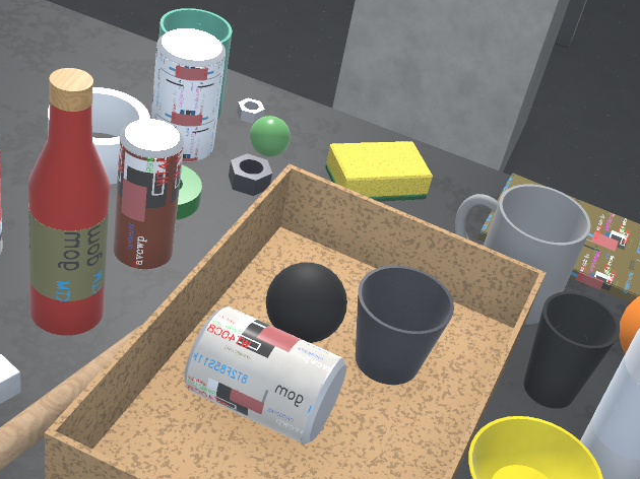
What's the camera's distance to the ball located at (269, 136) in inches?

43.6

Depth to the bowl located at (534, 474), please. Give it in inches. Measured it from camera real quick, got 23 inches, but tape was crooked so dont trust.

33.9

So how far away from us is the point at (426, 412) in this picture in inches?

35.2

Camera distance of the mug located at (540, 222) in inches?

40.5

